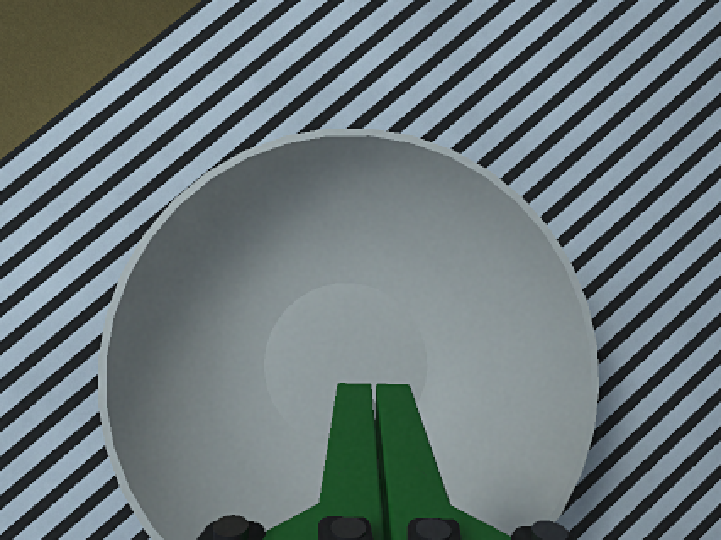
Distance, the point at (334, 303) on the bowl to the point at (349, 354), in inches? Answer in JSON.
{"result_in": 1}
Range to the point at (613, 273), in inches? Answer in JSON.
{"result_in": 12.7}
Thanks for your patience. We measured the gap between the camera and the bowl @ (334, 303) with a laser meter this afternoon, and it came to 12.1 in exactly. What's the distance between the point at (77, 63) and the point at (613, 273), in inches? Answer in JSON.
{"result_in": 35.3}
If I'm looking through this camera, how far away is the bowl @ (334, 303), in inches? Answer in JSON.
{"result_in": 12.1}
